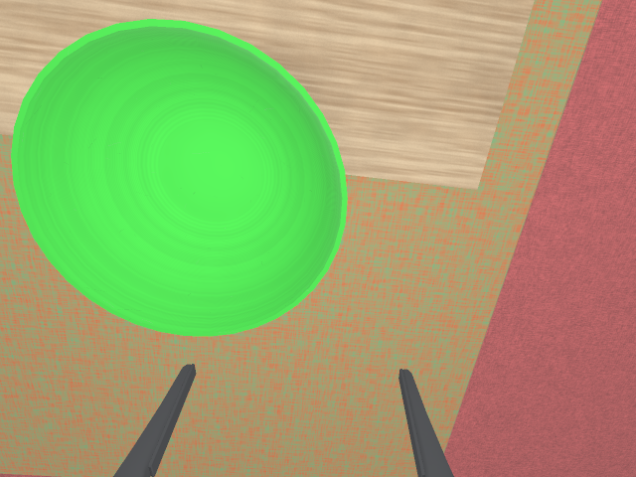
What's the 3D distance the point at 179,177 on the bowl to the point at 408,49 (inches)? About 7 in.
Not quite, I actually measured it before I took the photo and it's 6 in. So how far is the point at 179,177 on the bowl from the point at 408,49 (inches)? 6 in
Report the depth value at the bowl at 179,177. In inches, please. The camera is 10 in from the bowl at 179,177.
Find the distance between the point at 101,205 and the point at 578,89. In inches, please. It comes to 45 in.
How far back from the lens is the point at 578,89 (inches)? It's 39 in away.
